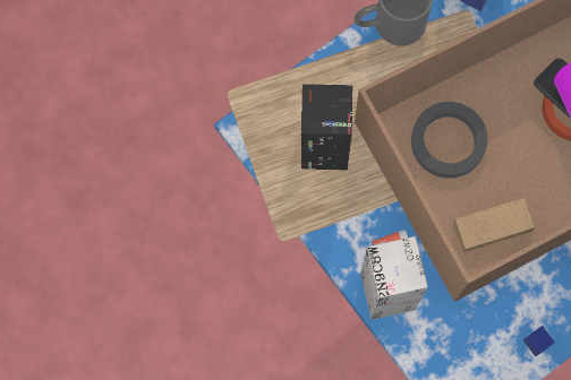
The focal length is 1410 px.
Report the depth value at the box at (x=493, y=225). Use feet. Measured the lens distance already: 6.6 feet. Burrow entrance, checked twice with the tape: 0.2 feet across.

6.6 feet.

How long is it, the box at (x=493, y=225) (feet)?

It's 0.4 feet long.

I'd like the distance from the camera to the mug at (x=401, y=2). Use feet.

Depth: 7 feet.

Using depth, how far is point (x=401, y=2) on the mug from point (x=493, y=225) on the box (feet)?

It comes to 1.2 feet.

